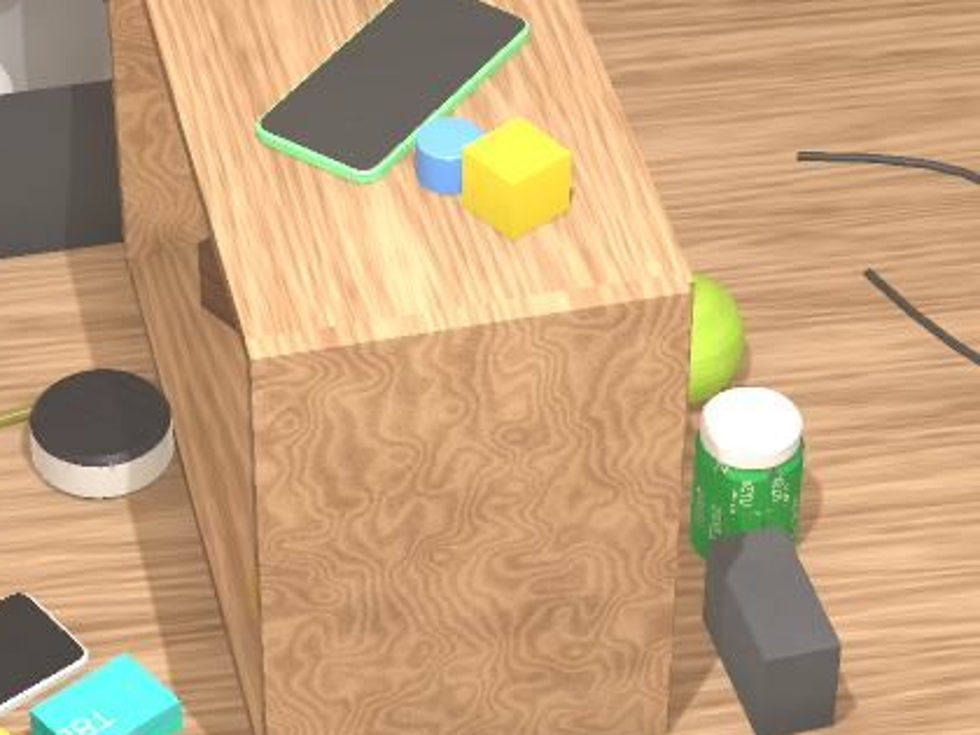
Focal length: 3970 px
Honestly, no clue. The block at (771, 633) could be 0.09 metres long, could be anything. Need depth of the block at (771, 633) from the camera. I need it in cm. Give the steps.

Actual size ~ 11.8 cm
Endpoints: (727, 536), (816, 729)
Size in pixels = sqrt((816 - 727)**2 + (729 - 536)**2) = 213 px
Distance = focal length * actual size / size in pixels = 3970 * 11.8 / 213 = 219.9 cm
